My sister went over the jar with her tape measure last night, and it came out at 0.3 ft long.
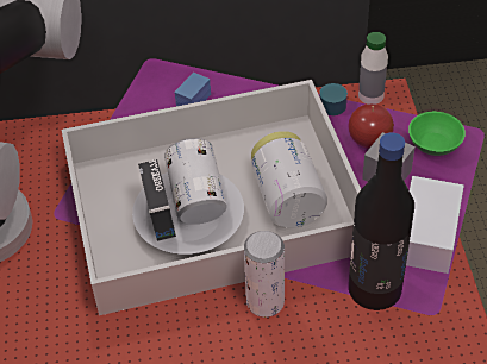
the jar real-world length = 0.3 ft
